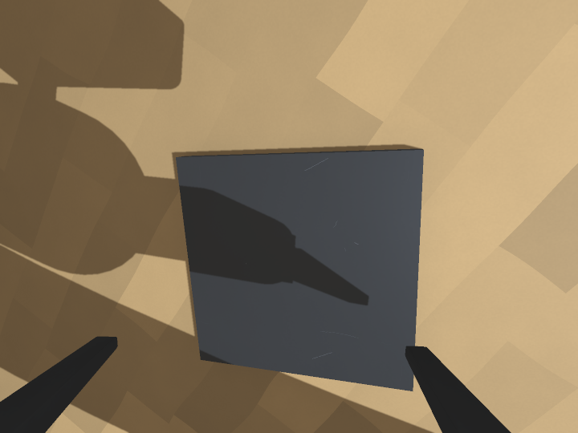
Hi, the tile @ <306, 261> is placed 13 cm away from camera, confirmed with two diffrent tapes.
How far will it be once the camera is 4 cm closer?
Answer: That comes to 9 cm.
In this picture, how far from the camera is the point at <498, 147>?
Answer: The depth is 11 cm.
